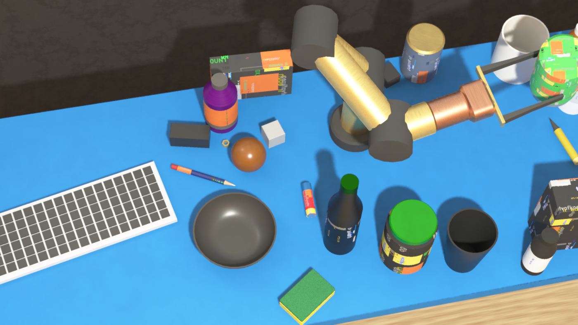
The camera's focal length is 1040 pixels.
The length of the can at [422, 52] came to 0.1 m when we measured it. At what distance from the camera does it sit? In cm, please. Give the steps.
Actual size ≈ 10.0 cm (given)
Edges: (414, 83), (429, 23)
Size in pixels = sqrt((429 - 414)^2 + (83 - 23)^2) = 62 px
Depth = focal length * actual size / size in pixels = 1040 * 10.0 / 62 = 167.7 cm
